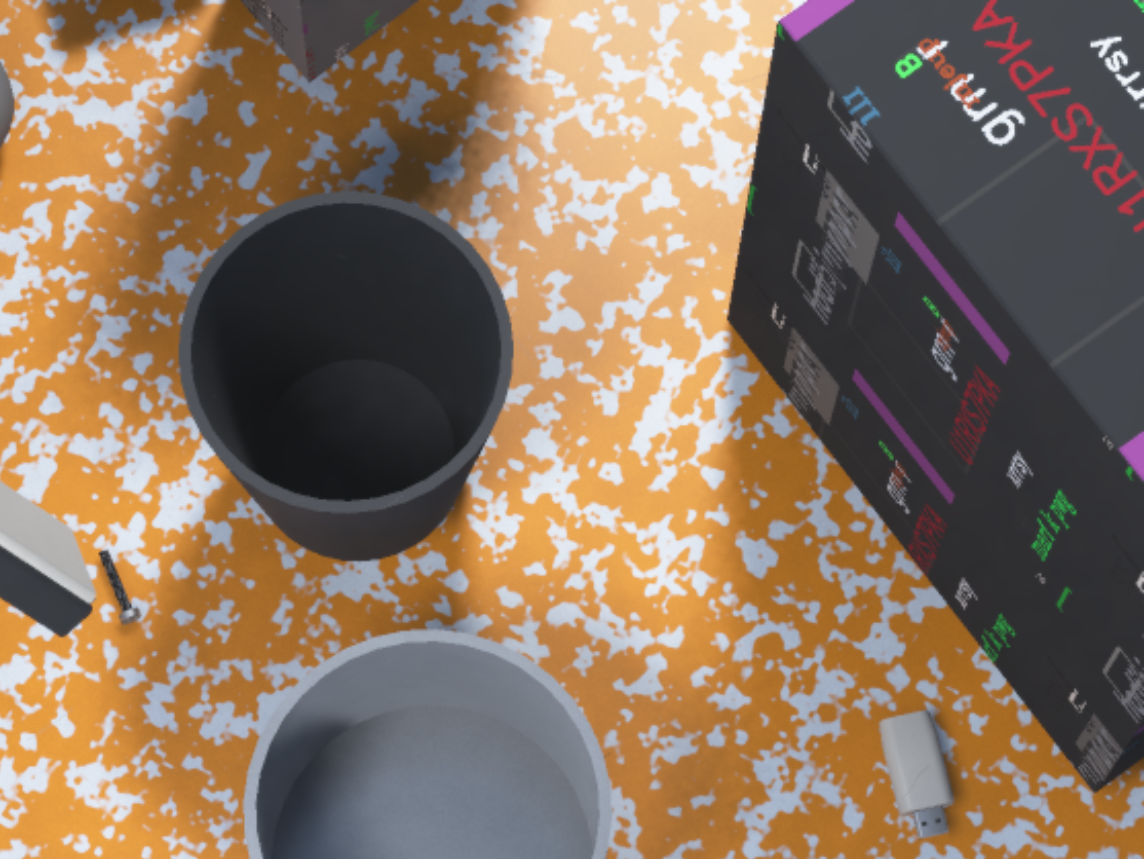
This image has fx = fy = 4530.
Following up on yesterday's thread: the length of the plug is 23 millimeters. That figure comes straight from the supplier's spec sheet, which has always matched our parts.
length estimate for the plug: 23 millimeters
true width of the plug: 10 millimeters
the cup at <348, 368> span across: 60 millimeters
